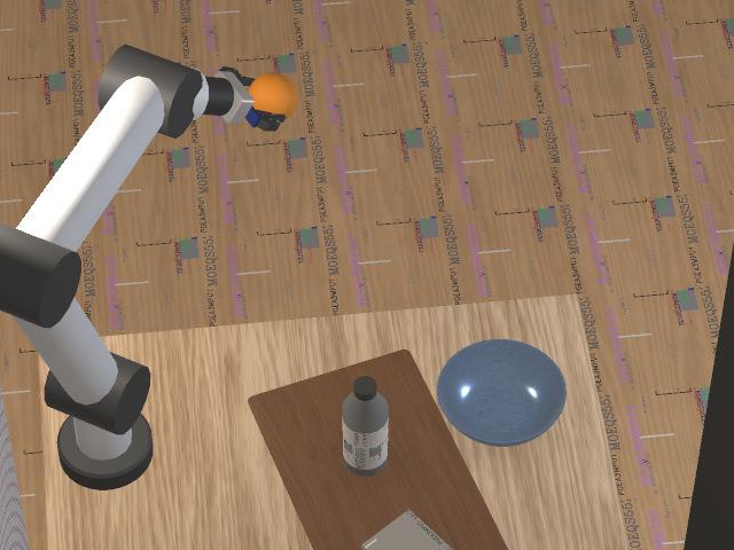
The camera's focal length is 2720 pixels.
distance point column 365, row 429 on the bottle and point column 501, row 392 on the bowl 0.25 m.
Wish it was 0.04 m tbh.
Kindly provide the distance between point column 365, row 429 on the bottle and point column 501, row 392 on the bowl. 0.25 m.
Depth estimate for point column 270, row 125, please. 3.63 m.
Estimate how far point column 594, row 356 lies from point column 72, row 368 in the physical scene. 1.46 m.
